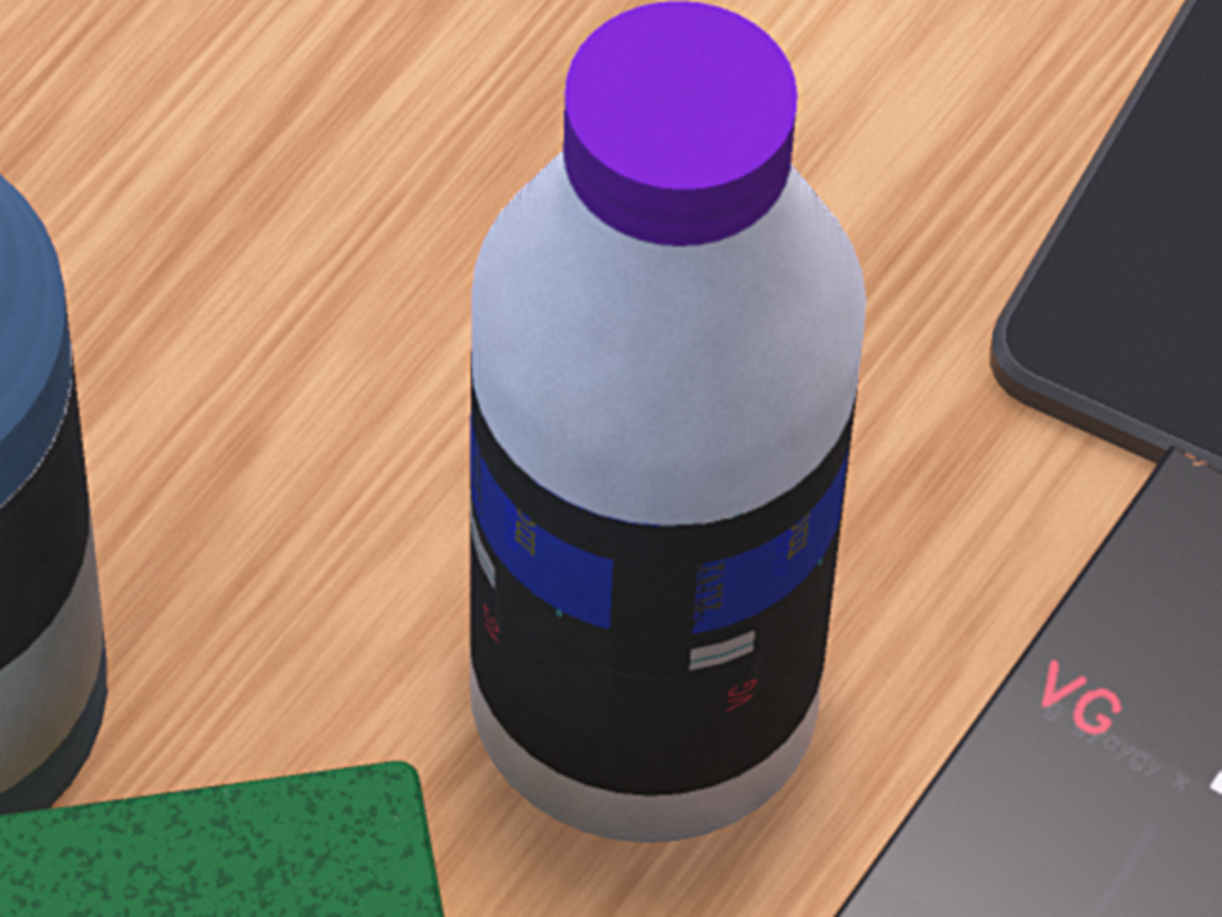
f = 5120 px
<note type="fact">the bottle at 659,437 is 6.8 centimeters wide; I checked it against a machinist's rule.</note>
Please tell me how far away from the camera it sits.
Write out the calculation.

Actual size = 6.8 cm, as given
Edge pixels: (472, 419), (853, 423)
Size in pixels = sqrt((853 - 472)^2 + (423 - 419)^2) = 381 px
Depth = focal length * actual size / size in pixels = 5120 * 6.8 / 381 = 91.4 cm
